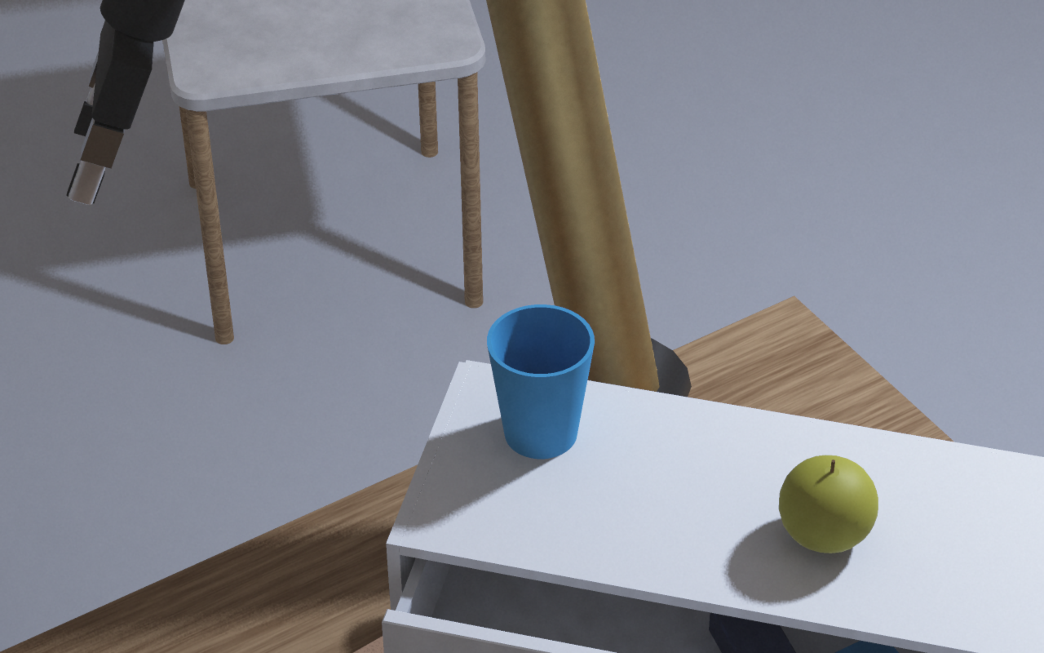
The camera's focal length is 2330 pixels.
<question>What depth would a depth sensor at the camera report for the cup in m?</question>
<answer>1.59</answer>
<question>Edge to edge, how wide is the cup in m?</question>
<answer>0.06</answer>
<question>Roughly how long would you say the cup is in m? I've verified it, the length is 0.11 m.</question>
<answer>0.11</answer>
